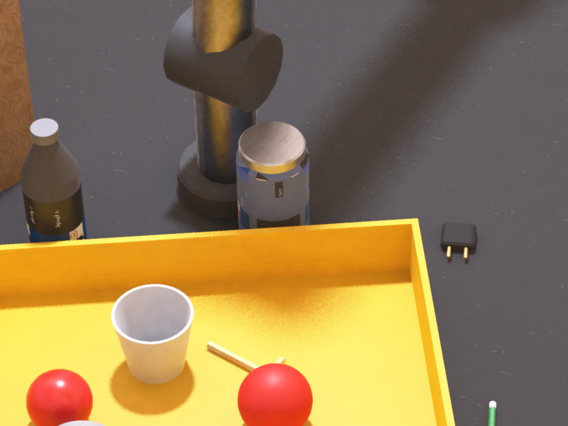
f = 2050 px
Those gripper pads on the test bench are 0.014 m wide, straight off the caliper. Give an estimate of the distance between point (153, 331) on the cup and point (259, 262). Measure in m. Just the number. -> 0.15
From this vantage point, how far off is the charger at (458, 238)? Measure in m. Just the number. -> 2.34
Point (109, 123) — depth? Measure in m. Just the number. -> 2.51
